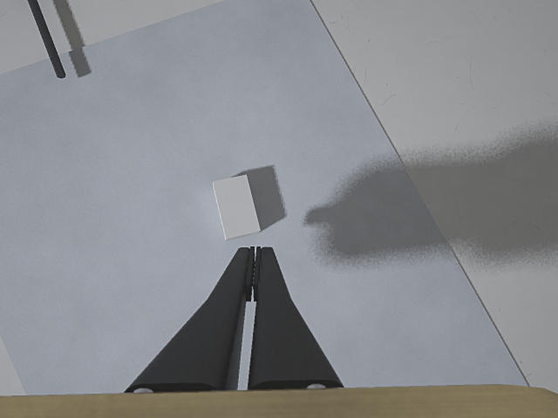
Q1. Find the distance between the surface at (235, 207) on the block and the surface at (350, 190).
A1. 7.1 centimeters

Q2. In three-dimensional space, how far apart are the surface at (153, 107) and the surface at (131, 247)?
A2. 7.9 centimeters

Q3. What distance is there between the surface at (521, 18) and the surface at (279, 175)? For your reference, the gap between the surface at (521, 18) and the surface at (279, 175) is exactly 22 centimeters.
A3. 22 centimeters

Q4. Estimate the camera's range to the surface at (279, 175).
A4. 20.3 centimeters

